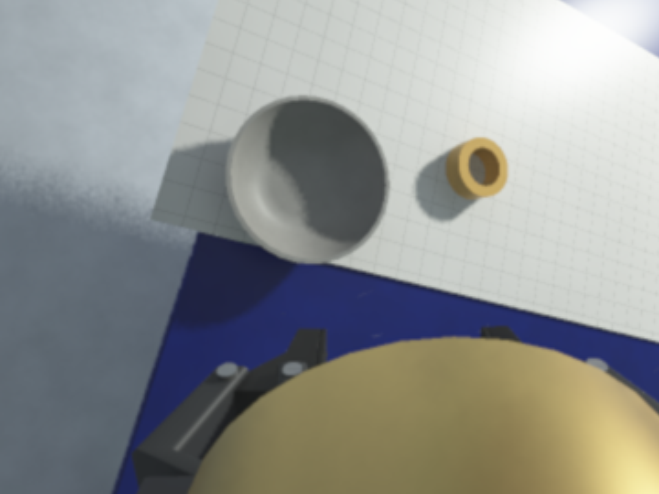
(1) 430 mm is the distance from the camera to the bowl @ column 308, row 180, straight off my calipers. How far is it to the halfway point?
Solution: 215 mm
